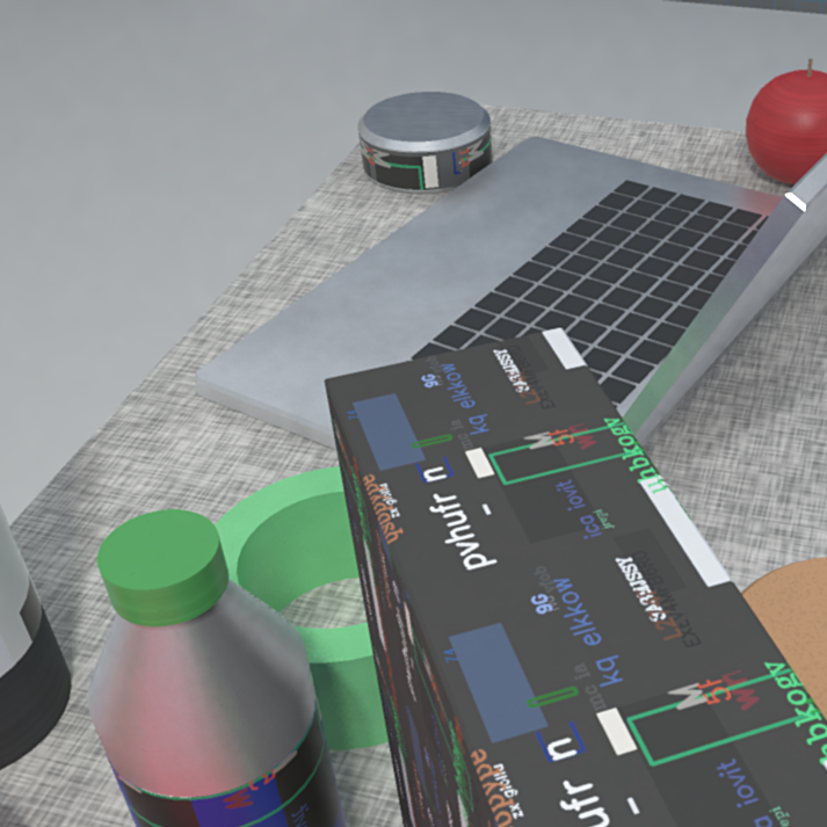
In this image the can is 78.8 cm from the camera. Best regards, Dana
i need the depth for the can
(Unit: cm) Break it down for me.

Depth = 78.8 cm (from the question)
There's nothing to calculate: the depth is 78.8 cm.
